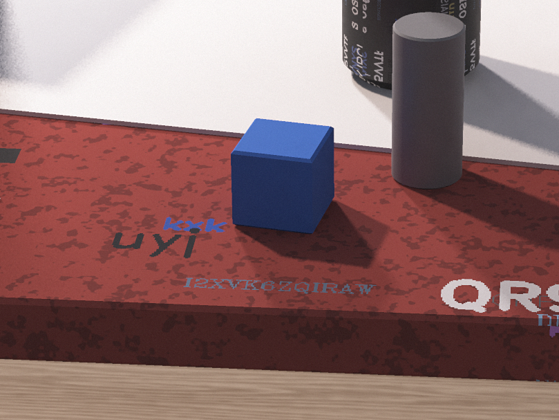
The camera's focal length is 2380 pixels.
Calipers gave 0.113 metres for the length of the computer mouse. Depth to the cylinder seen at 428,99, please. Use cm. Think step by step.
Actual size ≈ 7.3 cm
Edge pixels: (427, 189), (429, 12)
Size in the image = √((429 - 427)² + (189 - 12)²) = 177 px
Distance = focal length × actual size / size in the image = 2380 × 7.3 / 177 = 98.2 cm
